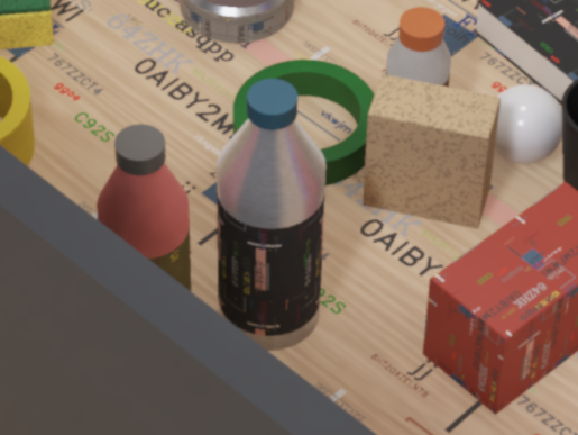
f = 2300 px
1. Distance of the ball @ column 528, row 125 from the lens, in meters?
1.553 metres
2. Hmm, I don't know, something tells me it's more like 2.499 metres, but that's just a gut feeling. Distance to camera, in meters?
1.553 metres
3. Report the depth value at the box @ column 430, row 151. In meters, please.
1.508 metres
